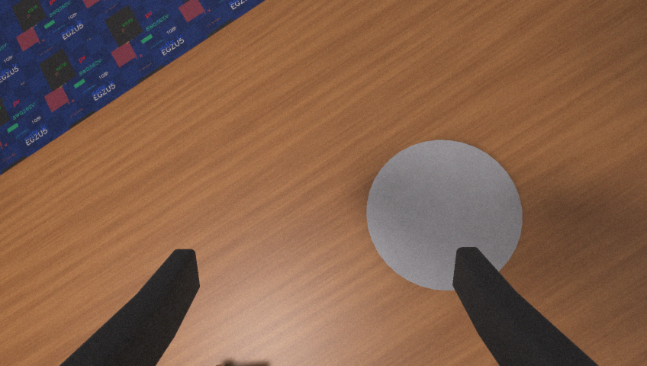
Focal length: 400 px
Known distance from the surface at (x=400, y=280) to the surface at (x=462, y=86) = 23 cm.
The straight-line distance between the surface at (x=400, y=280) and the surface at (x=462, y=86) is 23 cm.
